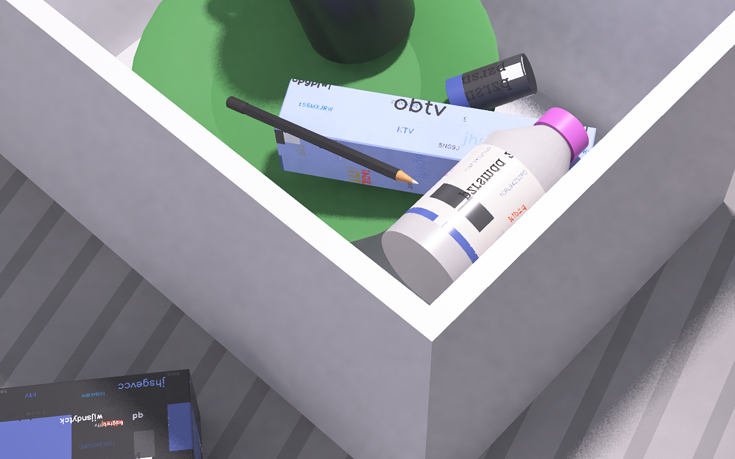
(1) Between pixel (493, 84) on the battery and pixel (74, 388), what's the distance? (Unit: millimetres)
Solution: 304 millimetres
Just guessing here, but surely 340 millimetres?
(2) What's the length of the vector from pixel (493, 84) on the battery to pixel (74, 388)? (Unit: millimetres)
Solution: Roughly 304 millimetres.
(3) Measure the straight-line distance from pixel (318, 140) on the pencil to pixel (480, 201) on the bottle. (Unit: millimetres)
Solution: That's roughly 117 millimetres.
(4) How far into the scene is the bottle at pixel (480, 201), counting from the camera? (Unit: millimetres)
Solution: 781 millimetres, roughly.
